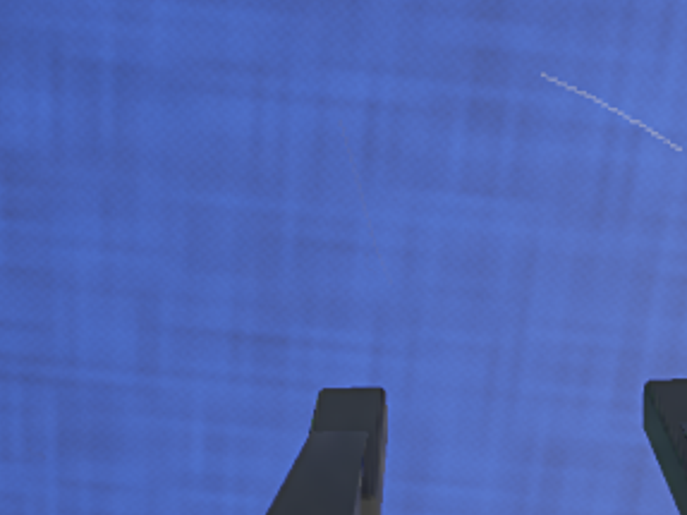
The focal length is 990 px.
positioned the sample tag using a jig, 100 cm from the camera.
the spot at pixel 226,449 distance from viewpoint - 25.2 cm.
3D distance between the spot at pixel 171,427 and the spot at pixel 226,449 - 1.4 cm.
